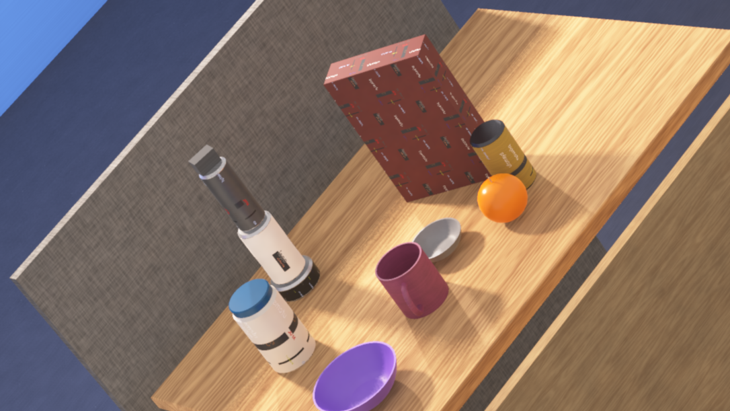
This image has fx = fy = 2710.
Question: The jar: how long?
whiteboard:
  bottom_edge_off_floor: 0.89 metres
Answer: 0.17 metres

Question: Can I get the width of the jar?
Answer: 0.08 metres

